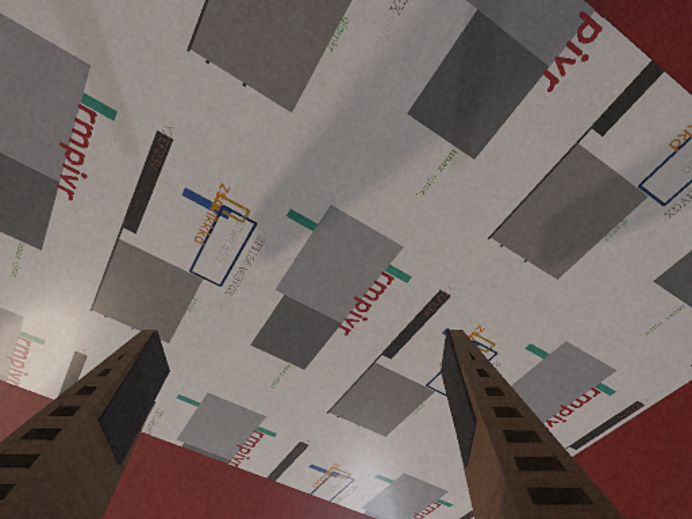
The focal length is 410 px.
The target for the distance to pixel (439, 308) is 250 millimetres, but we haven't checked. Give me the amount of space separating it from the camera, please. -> Roughly 140 millimetres.
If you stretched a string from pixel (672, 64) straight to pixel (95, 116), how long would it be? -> Roughly 146 millimetres.
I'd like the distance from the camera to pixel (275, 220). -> Roughly 125 millimetres.
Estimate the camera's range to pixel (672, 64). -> Roughly 100 millimetres.
